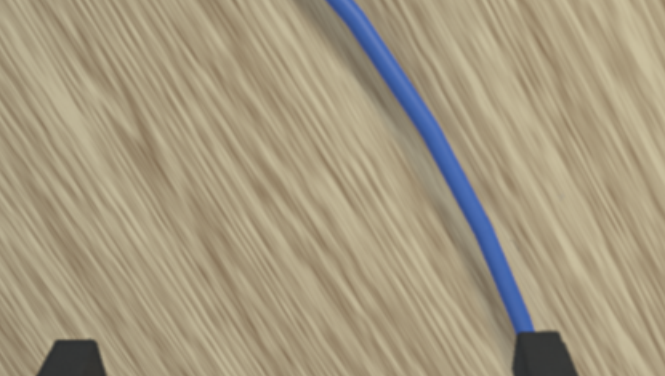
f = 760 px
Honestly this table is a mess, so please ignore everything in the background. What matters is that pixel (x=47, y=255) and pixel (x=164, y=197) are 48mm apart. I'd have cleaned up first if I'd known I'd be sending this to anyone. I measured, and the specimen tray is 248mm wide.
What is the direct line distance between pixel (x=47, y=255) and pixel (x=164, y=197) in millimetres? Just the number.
48
